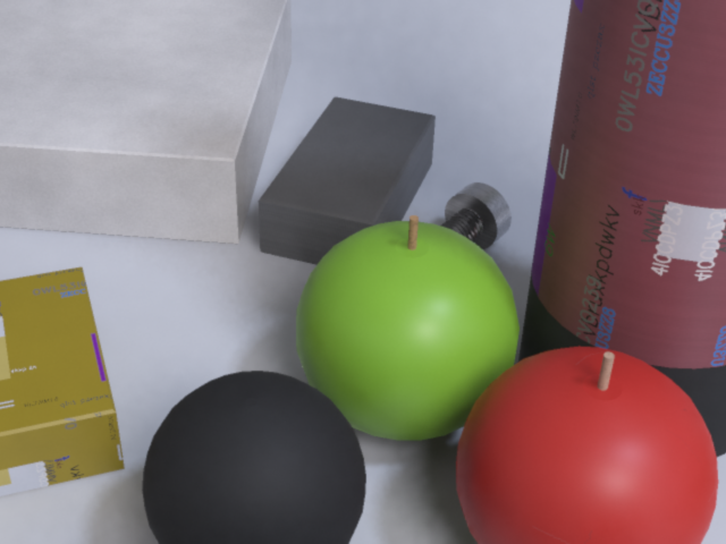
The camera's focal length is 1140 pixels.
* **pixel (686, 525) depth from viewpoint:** 268mm.
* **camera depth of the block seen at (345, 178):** 412mm.
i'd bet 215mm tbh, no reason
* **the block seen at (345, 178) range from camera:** 412mm.
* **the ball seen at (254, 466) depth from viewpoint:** 264mm.
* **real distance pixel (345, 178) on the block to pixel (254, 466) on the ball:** 168mm.
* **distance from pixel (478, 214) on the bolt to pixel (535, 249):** 75mm.
